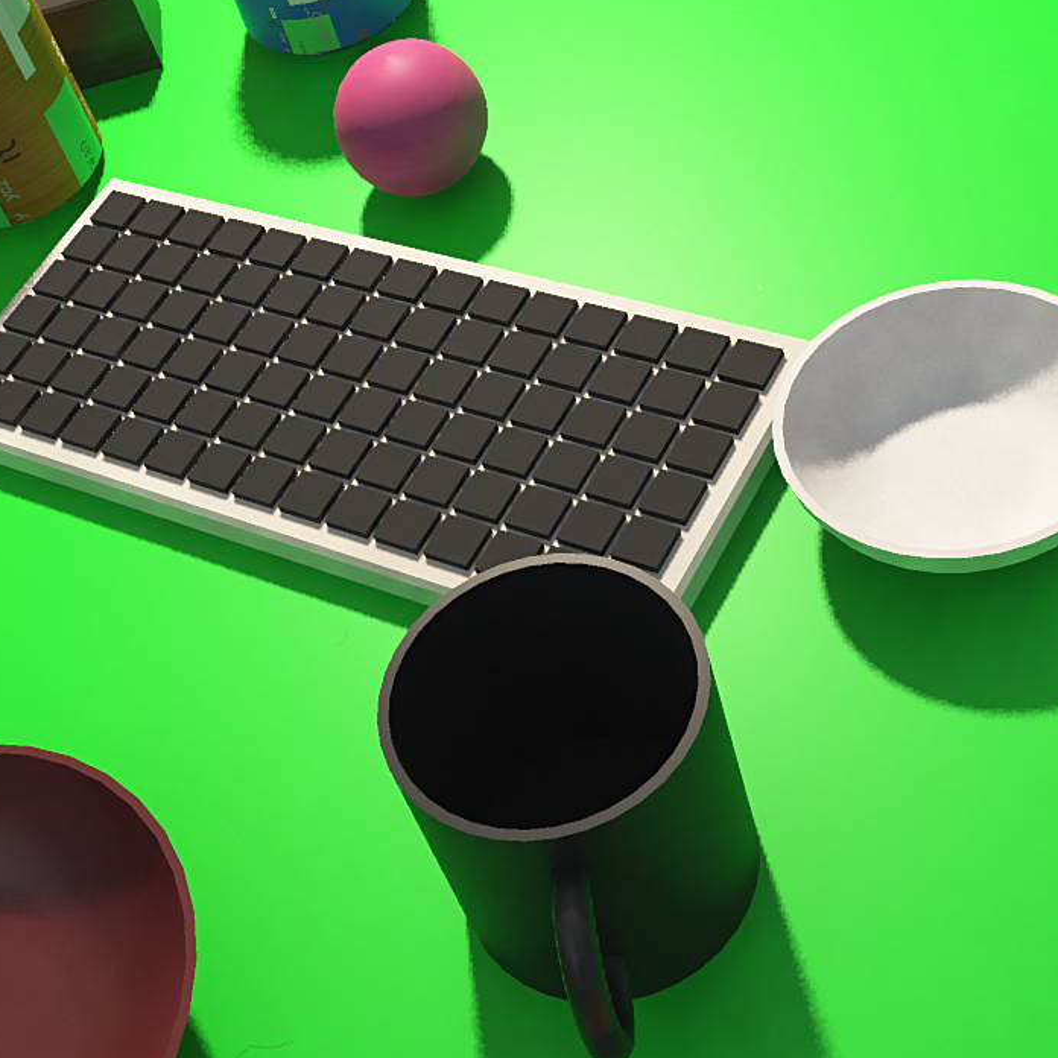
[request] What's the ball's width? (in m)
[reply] 0.055
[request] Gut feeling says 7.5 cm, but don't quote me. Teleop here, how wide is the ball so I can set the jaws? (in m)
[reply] 0.055
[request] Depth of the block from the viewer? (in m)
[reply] 0.841
